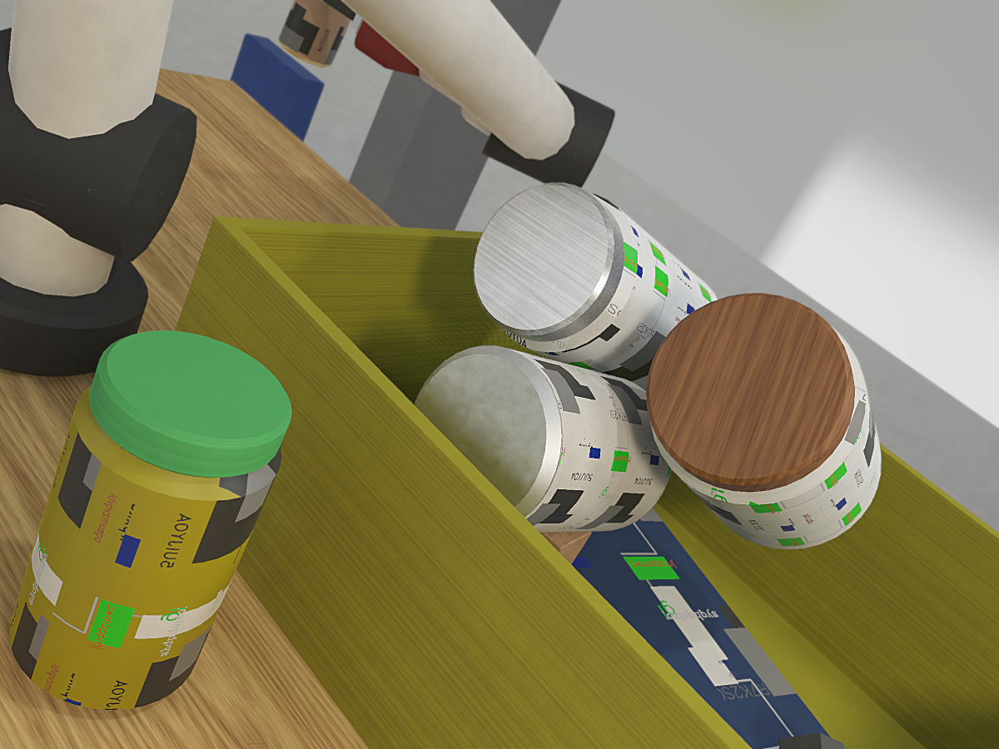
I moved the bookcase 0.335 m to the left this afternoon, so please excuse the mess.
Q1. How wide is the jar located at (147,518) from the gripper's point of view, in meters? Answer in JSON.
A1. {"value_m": 0.063}

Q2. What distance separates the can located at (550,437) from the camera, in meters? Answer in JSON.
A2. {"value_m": 0.372}

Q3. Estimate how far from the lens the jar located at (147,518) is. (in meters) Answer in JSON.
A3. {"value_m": 0.297}

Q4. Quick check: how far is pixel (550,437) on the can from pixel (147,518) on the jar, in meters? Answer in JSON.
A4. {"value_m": 0.146}

